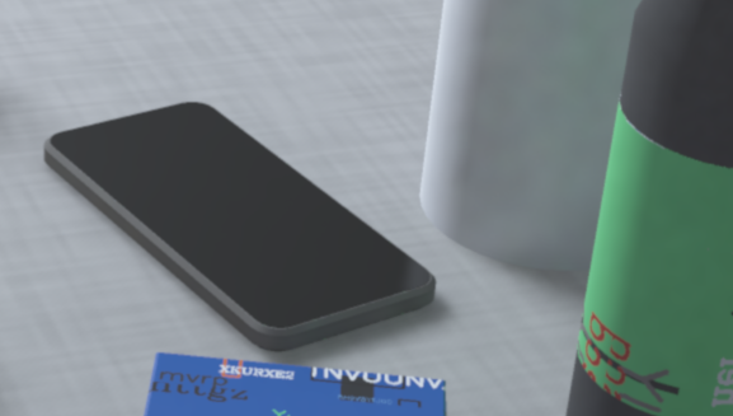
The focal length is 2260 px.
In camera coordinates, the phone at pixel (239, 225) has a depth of 71.9 cm.
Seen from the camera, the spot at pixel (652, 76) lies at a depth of 55.7 cm.
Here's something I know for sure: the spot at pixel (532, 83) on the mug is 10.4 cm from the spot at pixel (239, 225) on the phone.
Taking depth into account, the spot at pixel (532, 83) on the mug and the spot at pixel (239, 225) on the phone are 10.4 cm apart.
